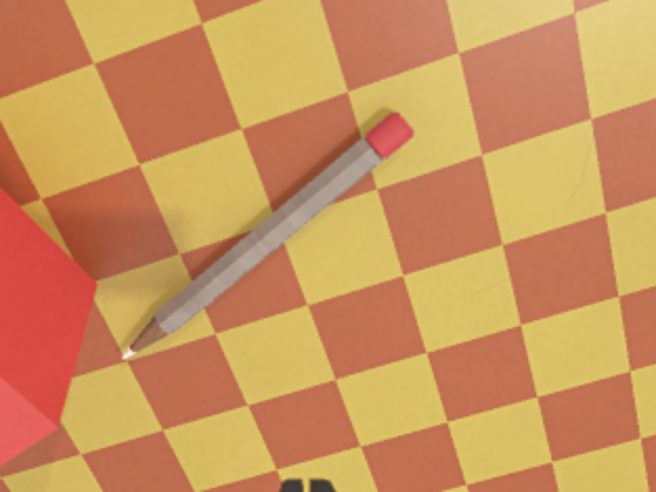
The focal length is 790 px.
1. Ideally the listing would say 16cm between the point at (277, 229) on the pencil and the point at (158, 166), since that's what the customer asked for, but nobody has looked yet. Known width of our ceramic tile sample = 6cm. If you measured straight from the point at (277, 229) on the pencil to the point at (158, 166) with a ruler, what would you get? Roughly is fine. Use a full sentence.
The straight-line distance between the point at (277, 229) on the pencil and the point at (158, 166) is 3cm.
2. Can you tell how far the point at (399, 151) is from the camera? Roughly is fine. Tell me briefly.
The camera depth at the point at (399, 151) is 20cm.
